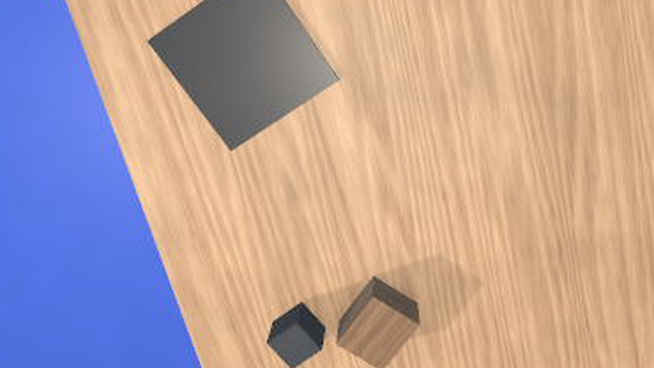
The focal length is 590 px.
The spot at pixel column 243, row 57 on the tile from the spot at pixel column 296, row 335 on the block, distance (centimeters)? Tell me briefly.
Close to 16.1 cm.

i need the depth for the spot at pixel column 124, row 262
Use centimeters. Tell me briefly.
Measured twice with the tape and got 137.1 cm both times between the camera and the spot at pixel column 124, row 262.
That's given as 137.1 cm.

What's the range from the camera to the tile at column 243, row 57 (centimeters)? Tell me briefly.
It's 31.6 cm away.

